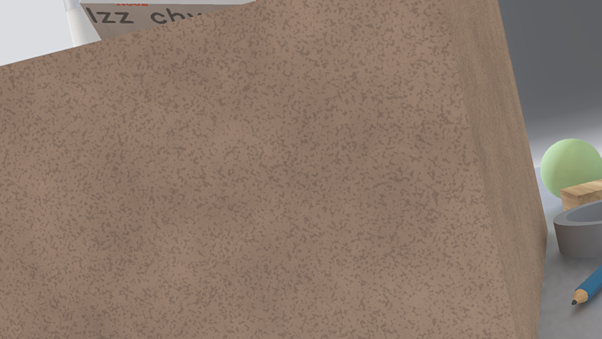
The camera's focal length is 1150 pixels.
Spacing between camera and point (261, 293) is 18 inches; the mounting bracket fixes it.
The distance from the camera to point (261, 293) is 18 inches.
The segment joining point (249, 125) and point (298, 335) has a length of 3.4 inches.
